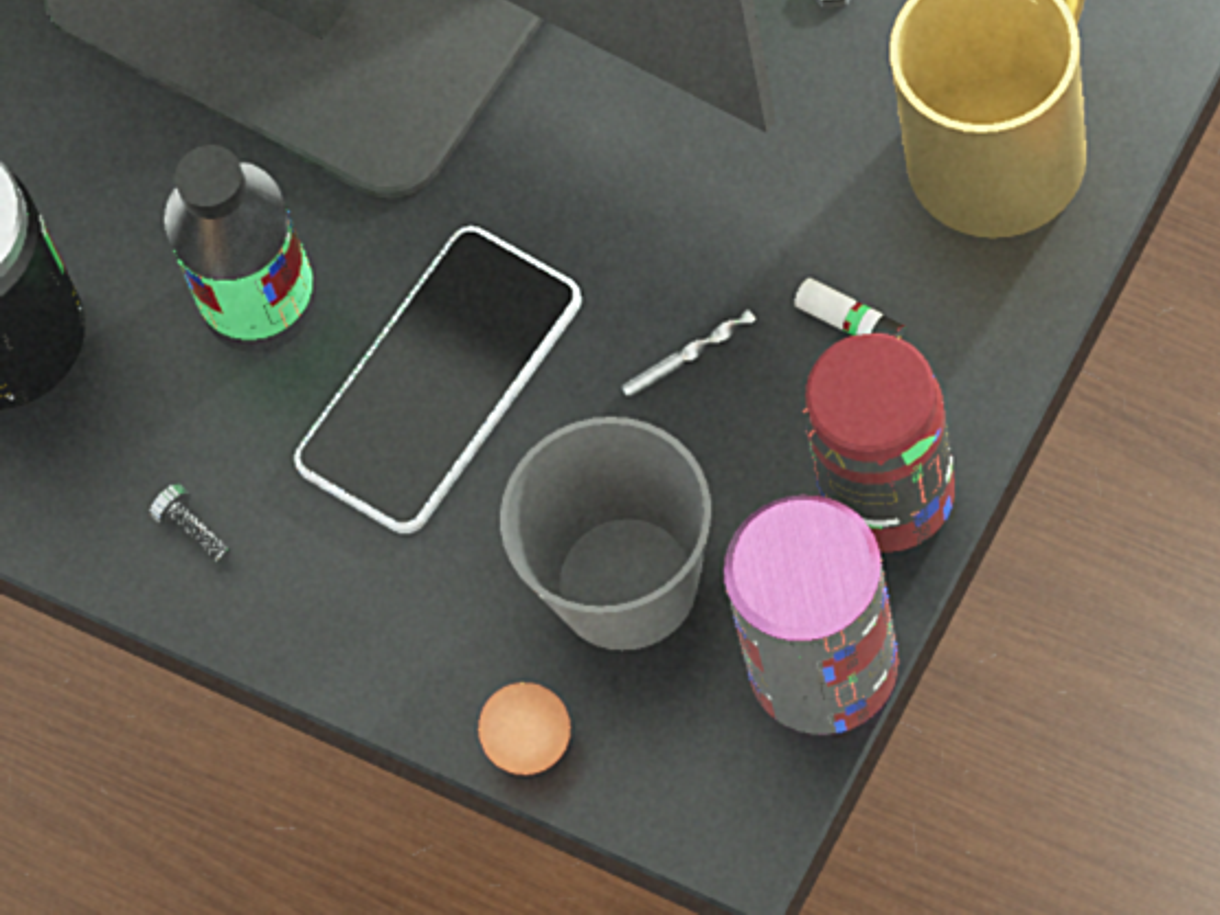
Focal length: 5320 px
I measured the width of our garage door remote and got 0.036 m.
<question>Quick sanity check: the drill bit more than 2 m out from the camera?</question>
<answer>Yep</answer>
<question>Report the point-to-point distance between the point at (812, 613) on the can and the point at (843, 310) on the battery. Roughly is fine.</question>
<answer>0.2 m</answer>
